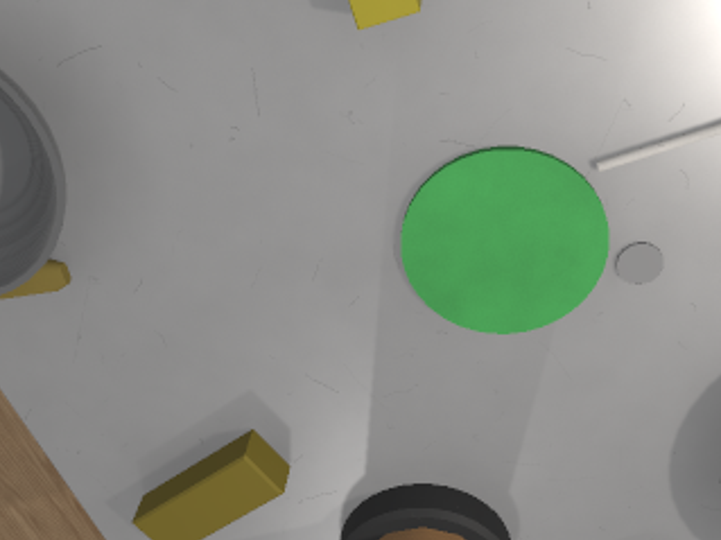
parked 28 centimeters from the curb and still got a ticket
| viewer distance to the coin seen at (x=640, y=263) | 38 centimeters |
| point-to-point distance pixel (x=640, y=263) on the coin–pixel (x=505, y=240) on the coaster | 6 centimeters |
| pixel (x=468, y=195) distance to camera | 37 centimeters |
